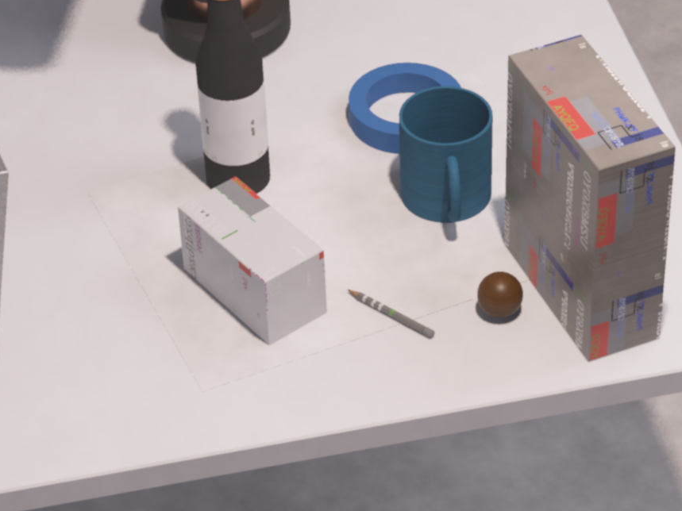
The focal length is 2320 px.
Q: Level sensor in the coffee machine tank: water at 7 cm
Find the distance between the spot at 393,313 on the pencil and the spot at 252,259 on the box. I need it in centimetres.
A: 14 cm
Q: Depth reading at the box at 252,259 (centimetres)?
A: 196 cm
